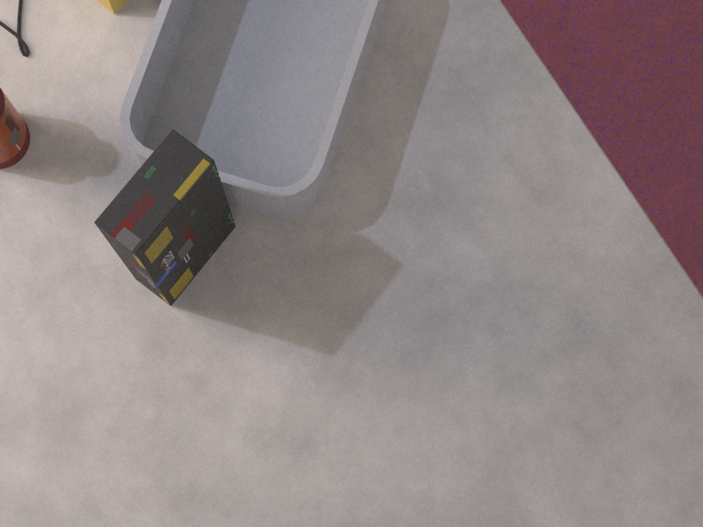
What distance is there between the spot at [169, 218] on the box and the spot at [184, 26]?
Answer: about 11.1 in
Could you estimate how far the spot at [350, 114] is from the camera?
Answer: about 44 in
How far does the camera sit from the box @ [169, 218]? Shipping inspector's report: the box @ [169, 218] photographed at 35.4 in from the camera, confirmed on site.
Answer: 35.4 in
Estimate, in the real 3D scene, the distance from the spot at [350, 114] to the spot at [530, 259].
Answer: about 7.7 in
